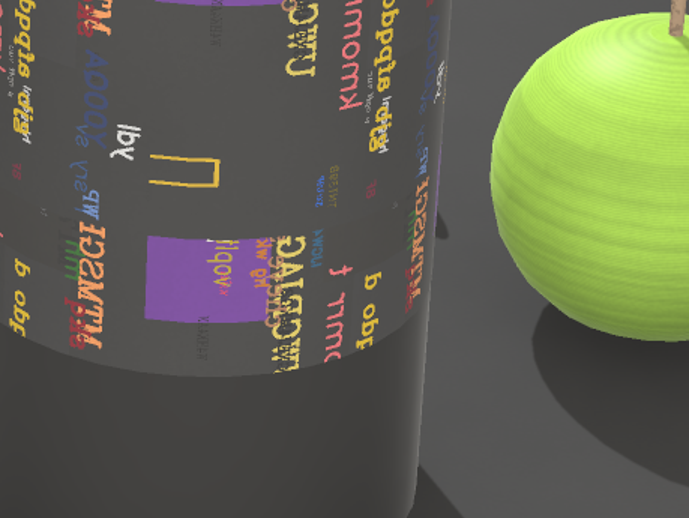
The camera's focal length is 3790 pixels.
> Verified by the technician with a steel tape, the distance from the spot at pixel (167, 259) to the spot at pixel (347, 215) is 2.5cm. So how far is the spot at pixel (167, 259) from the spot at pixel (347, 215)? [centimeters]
2.5cm
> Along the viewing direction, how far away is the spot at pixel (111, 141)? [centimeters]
49.7cm
